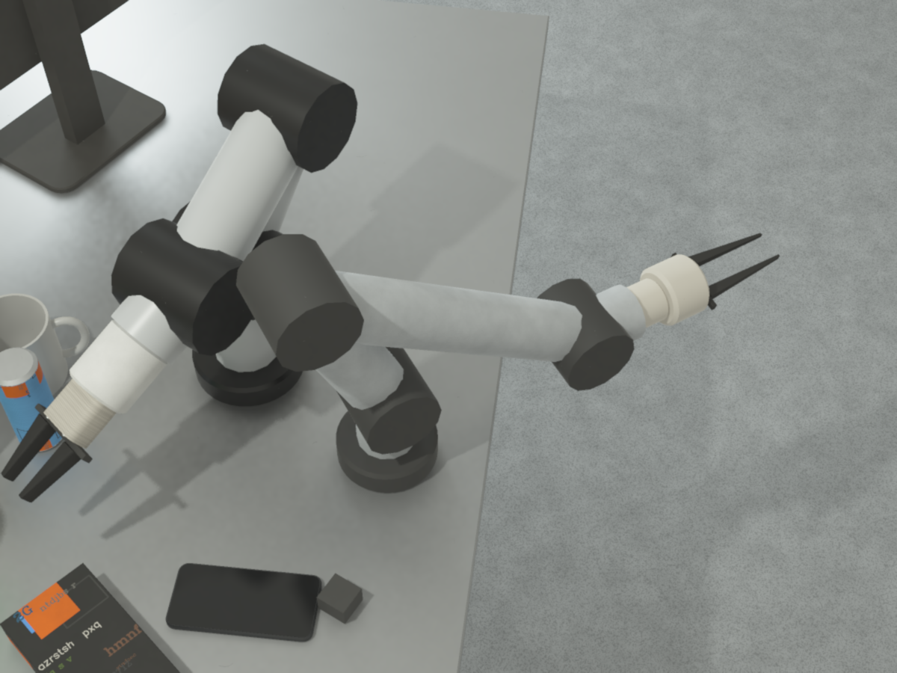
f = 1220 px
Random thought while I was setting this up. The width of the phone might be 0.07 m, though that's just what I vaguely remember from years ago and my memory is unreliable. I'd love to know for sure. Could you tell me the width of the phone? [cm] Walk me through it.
Distance from the camera ≈ 127.9 cm
Endpoints: (240, 635), (247, 569)
Size in pixels = √((247 - 240)² + (635 - 569)²) = 66 px
True size = distance from the camera × size in pixels / focal length = 127.9 × 66 / 1220 = 6.9 cm
